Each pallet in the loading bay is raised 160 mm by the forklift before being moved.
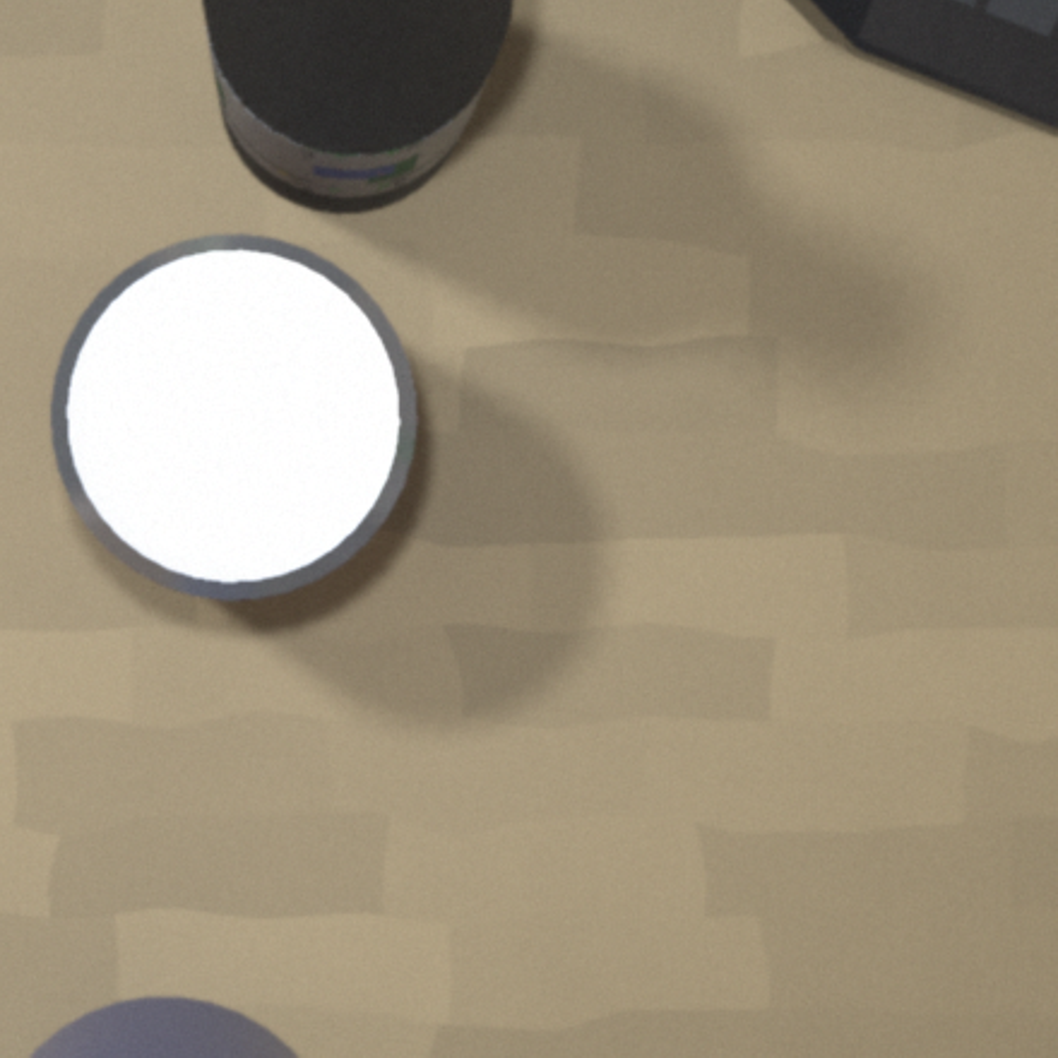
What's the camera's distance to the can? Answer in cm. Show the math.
Actual span ≈ 7.3 cm
Edge pixels: (51, 417), (414, 417)
Span in pixels = 414 - 51 = 363 px
Focal length ≈ 2890 px
Distance = focal length · actual span / span in pixels = 2890 · 7.3 / 363 = 58.1 cm
